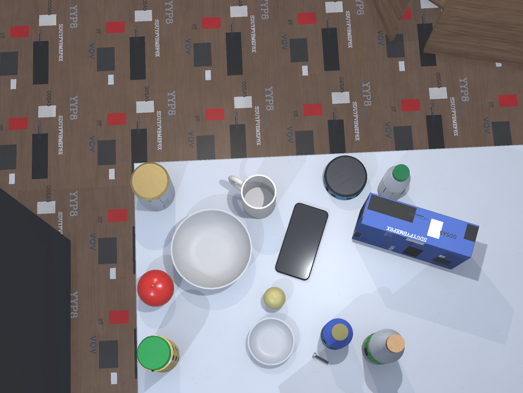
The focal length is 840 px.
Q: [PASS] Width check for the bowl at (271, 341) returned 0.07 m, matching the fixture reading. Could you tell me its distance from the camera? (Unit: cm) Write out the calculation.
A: Physical size ≈ 7.0 cm, as given
Edge pixels: (250, 351), (292, 330)
Size in the image = √((292 − 250)² + (351 − 330)²) = 47 px
Distance from the camera = focal length × physical size ÷ size in the image = 840 × 7.0 ÷ 47 = 125.1 cm
